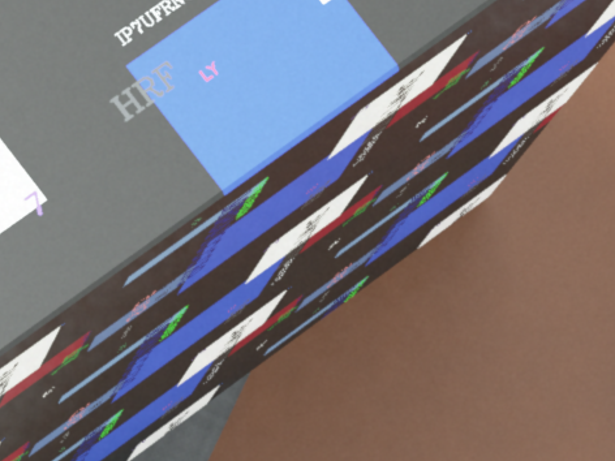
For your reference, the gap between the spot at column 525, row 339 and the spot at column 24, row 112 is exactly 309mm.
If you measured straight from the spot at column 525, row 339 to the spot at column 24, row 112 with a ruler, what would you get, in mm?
309 millimetres
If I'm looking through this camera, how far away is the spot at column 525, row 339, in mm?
about 933 millimetres
